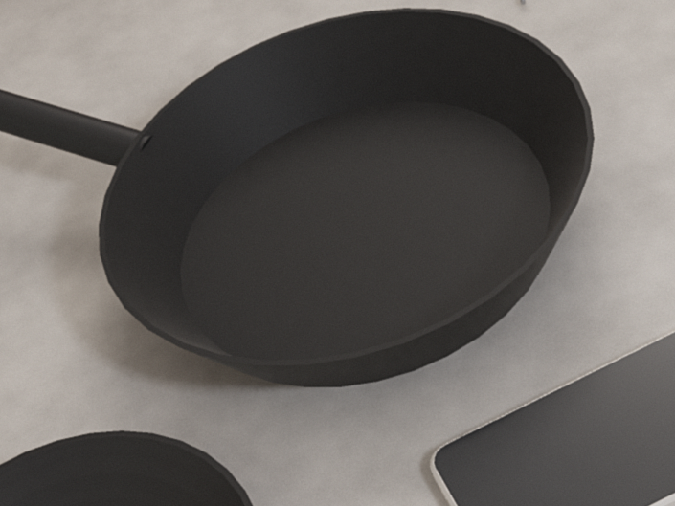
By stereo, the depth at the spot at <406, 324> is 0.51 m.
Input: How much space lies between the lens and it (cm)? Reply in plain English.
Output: 51 cm from the camera.
